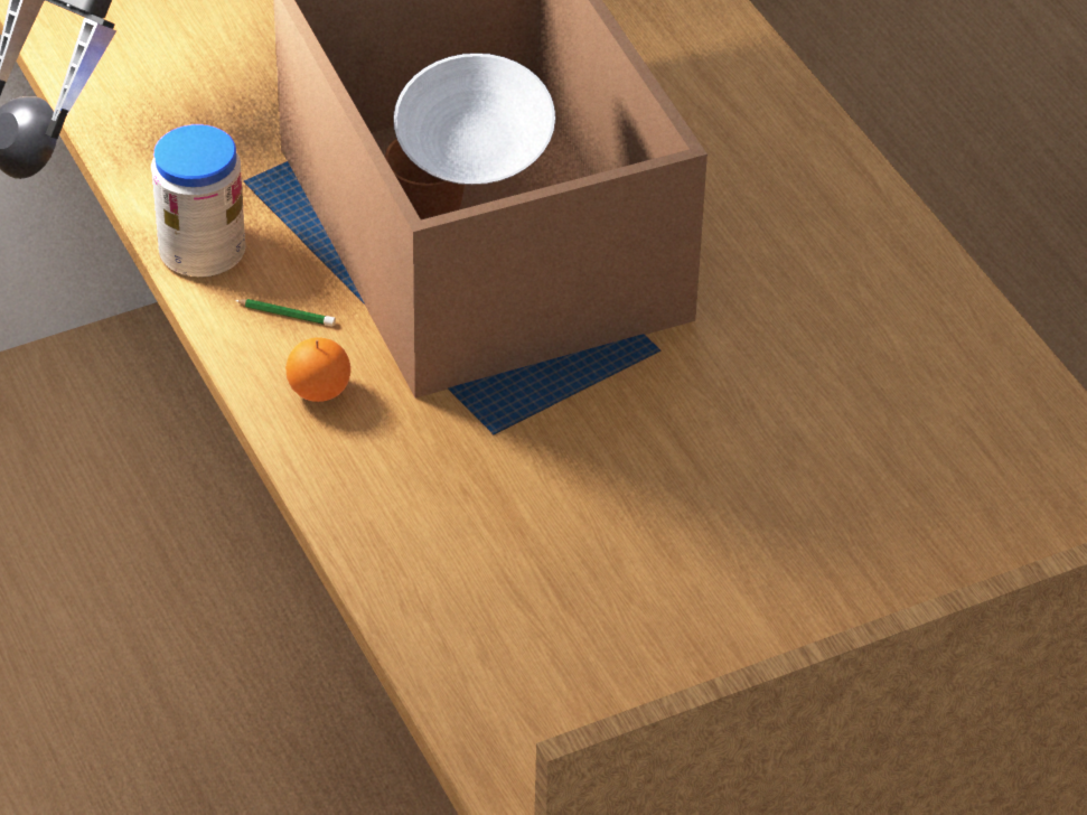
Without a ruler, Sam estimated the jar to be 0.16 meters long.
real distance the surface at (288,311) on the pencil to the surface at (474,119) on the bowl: 0.27 meters
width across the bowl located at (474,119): 0.16 meters
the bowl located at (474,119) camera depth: 3.28 meters
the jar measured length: 0.15 meters
